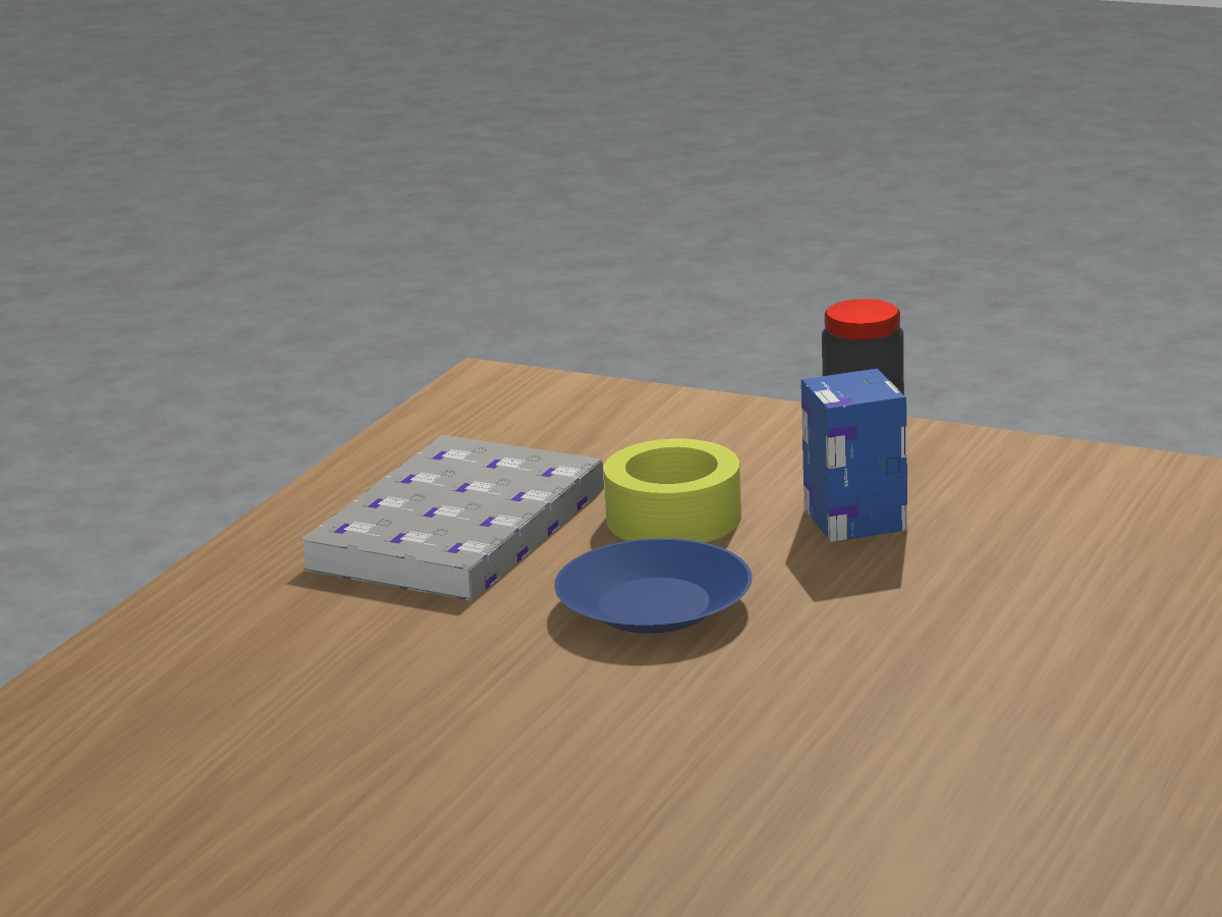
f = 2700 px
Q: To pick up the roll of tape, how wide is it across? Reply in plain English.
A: Just about 0.11 m.
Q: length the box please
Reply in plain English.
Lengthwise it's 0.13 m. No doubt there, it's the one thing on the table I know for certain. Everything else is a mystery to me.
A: 0.13 m.
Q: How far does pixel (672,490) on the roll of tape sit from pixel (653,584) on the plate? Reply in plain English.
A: It comes to 0.09 m.
